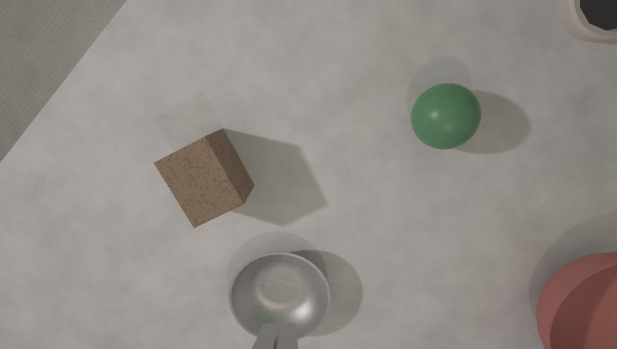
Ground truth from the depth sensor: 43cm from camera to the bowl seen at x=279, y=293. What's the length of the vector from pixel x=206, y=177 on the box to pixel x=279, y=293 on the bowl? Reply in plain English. The distance from pixel x=206, y=177 on the box to pixel x=279, y=293 on the bowl is 18.8cm.
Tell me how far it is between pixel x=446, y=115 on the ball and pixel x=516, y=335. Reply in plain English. The segment joining pixel x=446, y=115 on the ball and pixel x=516, y=335 has a length of 32.9cm.
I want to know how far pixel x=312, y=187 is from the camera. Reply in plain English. The z-distance from the camera to pixel x=312, y=187 is 40.1cm.
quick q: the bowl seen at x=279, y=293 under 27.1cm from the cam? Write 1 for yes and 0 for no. 0
